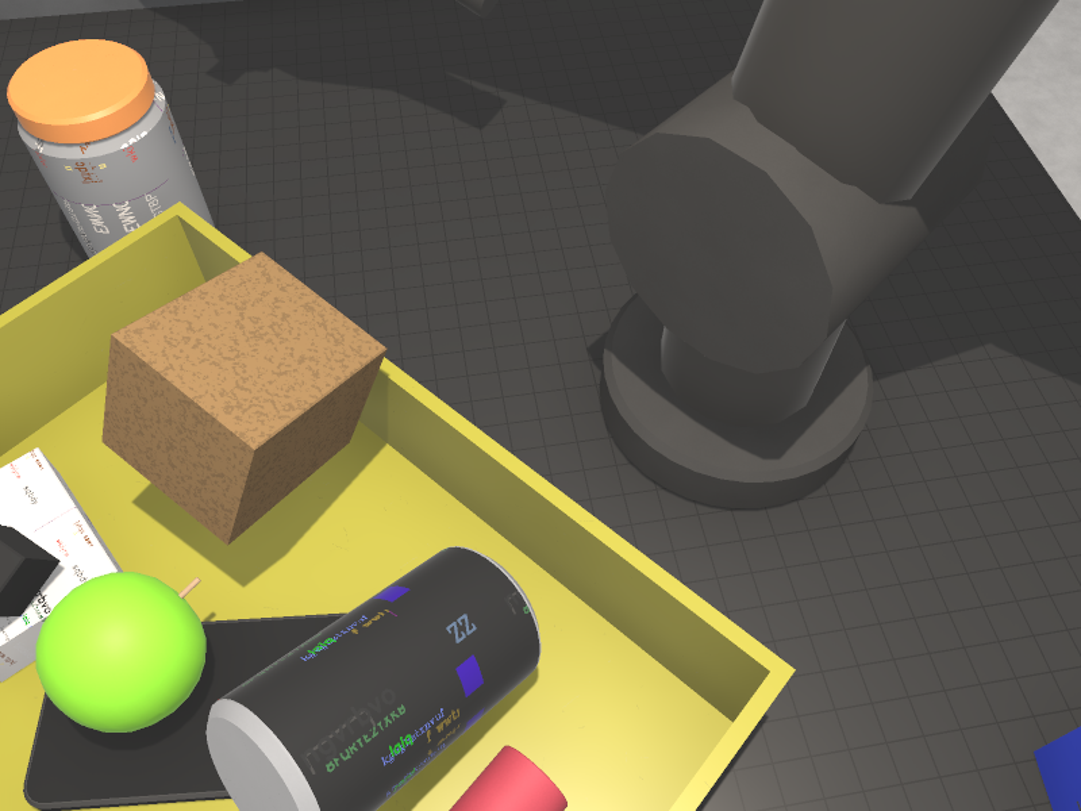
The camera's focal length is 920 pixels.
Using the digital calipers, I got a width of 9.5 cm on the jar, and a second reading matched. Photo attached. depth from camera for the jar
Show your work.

True size ≈ 9.5 cm (given)
Endpoints: (41, 171), (173, 121)
Size in pixels = √((173 − 41)² + (171 − 121)²) = 141 px
Distance = focal length × true size ÷ size in pixels = 920 × 9.5 ÷ 141 = 62.0 cm
